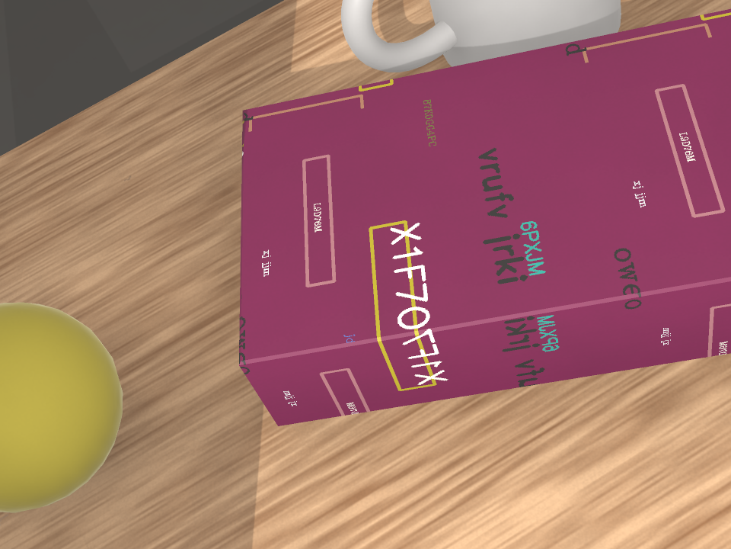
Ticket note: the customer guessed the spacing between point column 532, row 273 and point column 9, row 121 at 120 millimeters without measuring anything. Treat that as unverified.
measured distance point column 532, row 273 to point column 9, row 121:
1576 millimeters
